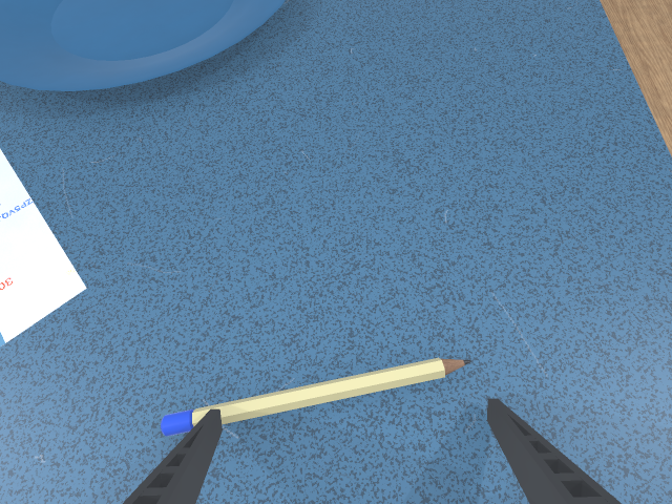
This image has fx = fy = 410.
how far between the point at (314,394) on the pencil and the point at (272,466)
around 3.2cm
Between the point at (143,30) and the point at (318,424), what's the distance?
around 31.2cm
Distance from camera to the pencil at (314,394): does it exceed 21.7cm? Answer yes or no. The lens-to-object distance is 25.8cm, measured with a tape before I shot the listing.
yes
